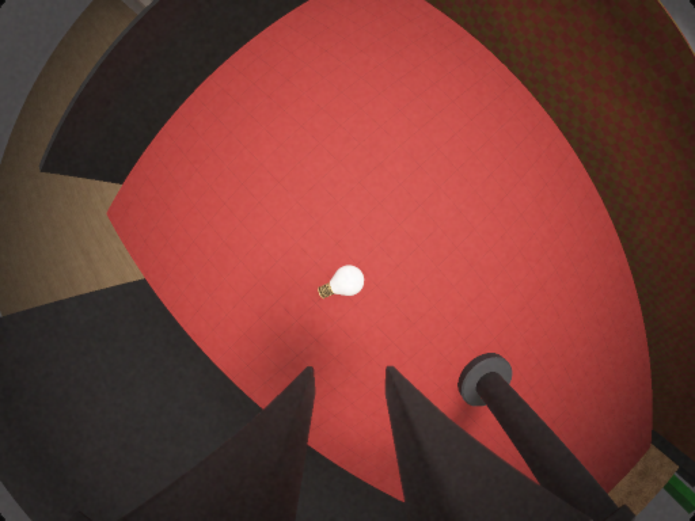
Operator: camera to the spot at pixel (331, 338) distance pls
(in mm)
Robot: ~355 mm
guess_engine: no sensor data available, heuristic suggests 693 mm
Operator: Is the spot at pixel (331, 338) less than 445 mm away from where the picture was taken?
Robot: Yes
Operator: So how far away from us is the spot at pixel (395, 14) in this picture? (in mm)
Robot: ~300 mm
